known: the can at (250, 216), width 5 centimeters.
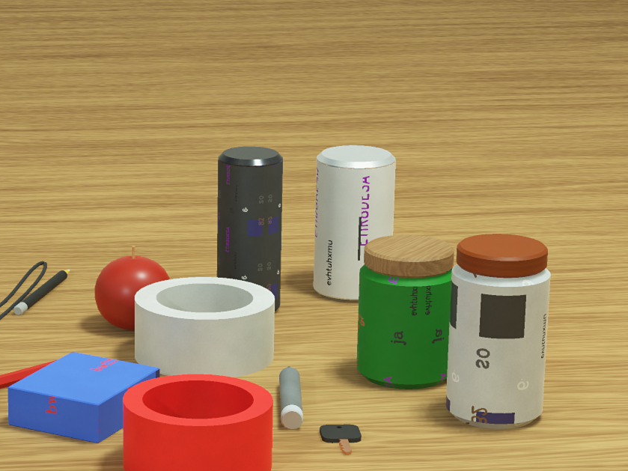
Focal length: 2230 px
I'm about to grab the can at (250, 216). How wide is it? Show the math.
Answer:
Real size = 5.0 cm (your figure)
No estimate is needed, so the answer is 5.0 cm.
